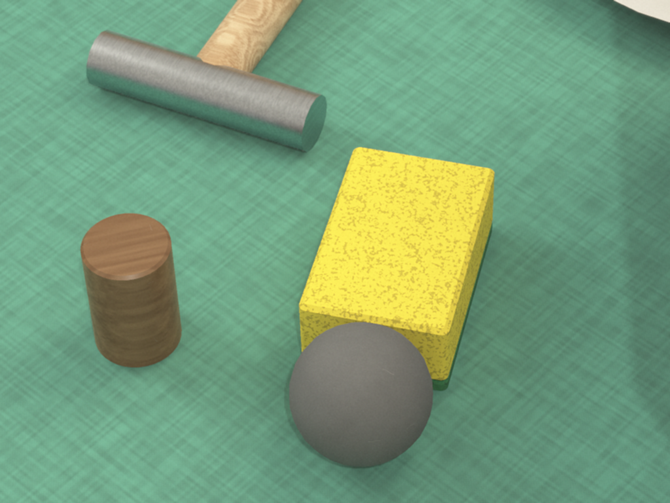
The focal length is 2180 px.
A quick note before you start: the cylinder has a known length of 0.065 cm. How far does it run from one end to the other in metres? Roughly 0.065 metres. The 0.065 cm figure must have the wrong number or unit.
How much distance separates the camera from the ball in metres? It's 0.828 metres away.
